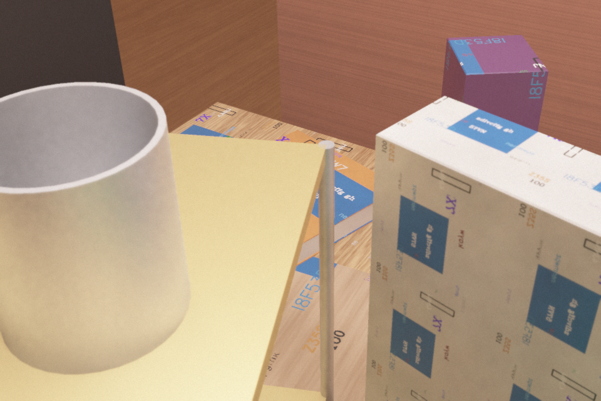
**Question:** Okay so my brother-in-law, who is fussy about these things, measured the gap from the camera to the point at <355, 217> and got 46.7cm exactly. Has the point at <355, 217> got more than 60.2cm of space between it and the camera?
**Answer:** No

